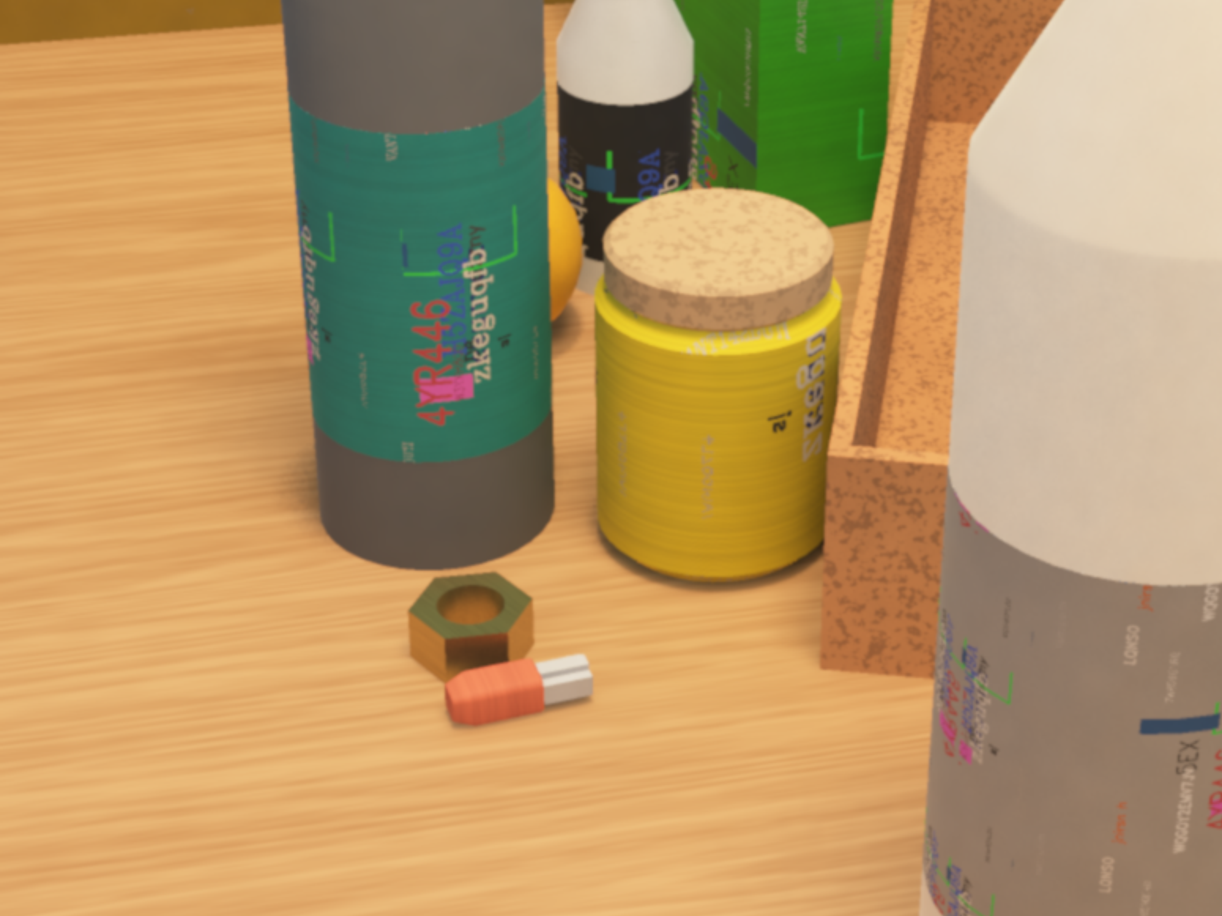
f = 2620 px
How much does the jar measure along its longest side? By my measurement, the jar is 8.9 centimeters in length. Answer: 8.9 centimeters
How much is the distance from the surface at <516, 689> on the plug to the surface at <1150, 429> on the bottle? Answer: 20.4 centimeters
